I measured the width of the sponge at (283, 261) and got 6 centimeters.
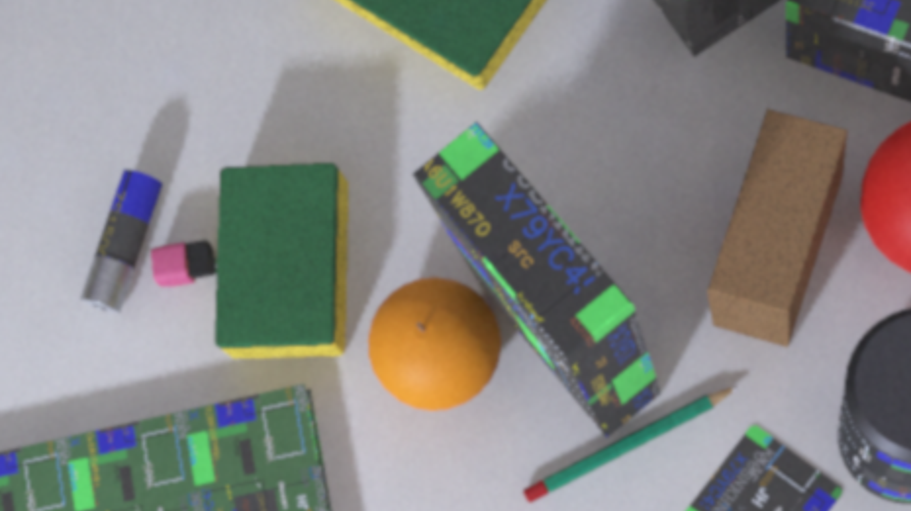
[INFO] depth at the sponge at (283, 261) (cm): 86
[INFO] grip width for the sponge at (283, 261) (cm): 6
